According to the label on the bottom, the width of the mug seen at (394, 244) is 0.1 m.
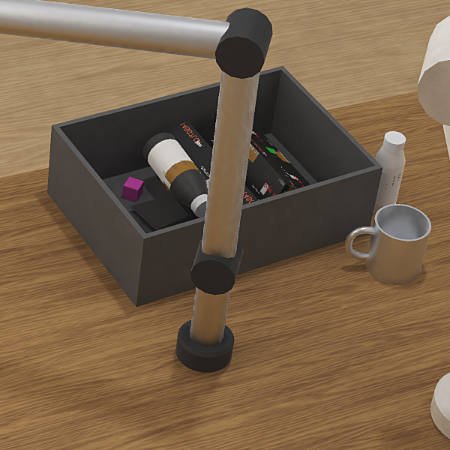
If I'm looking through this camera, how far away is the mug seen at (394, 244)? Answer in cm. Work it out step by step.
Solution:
Physical size = 10.0 cm, as given
Edge pixels: (369, 271), (422, 212)
Size in pixels = √((422 - 369)² + (271 - 212)²) = 79 px
Focal length ≈ 1800 px
Distance = focal length × physical size / size in pixels = 1800 × 10.0 / 79 = 227.8 cm
